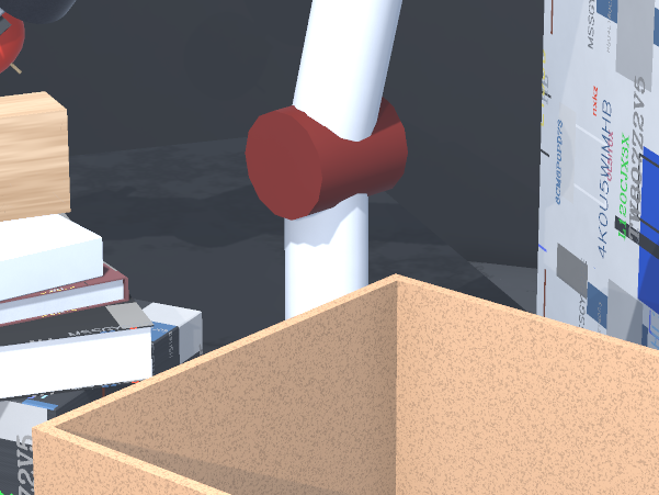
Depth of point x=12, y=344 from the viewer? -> 1.45 m
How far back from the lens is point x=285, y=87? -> 3.81 m
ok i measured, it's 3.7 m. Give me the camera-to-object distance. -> 3.7 m
